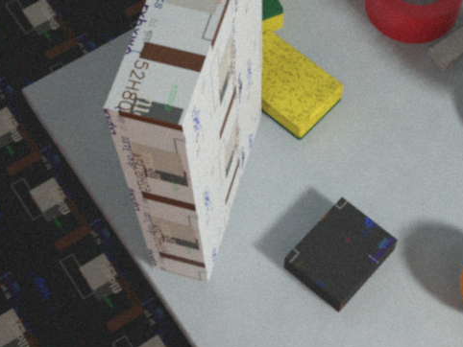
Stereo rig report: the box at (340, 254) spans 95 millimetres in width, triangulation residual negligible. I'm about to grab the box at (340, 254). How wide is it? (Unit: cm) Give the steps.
Actual size ≈ 9.5 cm (given)
So the width is 9.5 cm.
